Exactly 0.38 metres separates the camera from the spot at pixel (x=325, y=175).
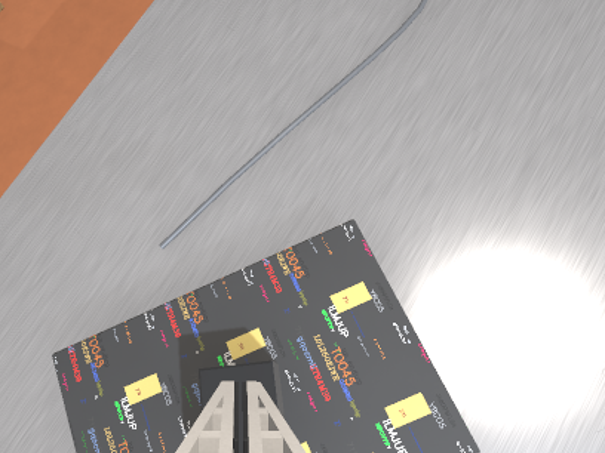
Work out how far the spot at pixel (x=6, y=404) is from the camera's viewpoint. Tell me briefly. Depth: 0.334 metres.
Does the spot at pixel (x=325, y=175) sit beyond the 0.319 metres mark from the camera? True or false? True.
